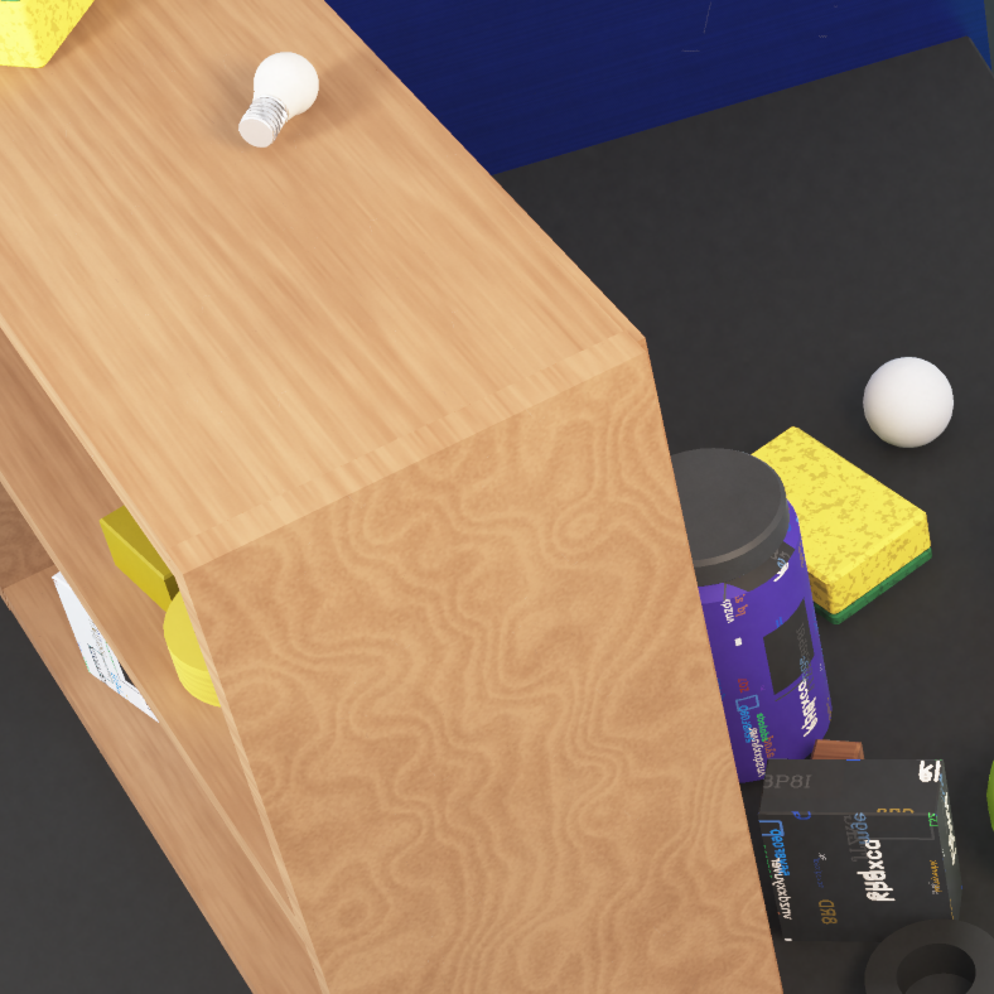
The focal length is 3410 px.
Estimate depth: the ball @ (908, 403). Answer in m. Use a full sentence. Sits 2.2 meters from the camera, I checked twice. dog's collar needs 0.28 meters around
In camera coordinates, the ball @ (908, 403) has a depth of 2.2 meters.
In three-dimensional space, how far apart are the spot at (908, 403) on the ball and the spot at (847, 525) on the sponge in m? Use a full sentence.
As the crow flies, the spot at (908, 403) on the ball to the spot at (847, 525) on the sponge is 0.11 meters.
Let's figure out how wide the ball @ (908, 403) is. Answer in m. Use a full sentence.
The width across the ball @ (908, 403) works out to 0.06 meters.
